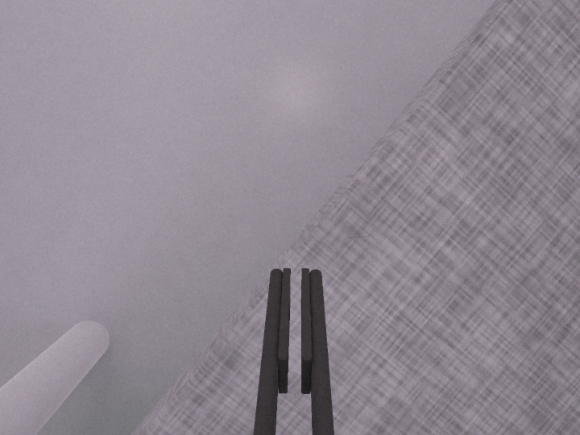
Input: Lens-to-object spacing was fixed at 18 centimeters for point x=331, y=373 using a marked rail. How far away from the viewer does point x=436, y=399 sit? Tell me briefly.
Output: 18.6 centimeters.
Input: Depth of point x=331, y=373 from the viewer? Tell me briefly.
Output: It's 18 centimeters away.
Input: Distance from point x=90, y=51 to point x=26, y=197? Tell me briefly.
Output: Straight line: 28 centimeters.
